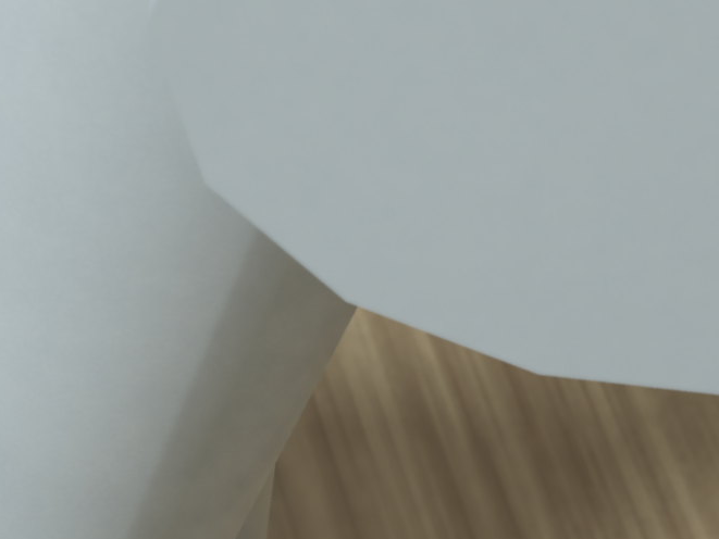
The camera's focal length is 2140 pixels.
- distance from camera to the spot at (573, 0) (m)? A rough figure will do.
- 0.18m
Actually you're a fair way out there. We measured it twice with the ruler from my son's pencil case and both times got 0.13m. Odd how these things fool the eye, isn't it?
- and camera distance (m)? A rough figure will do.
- 0.13m
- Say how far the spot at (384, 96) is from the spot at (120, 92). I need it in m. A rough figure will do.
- 0.04m
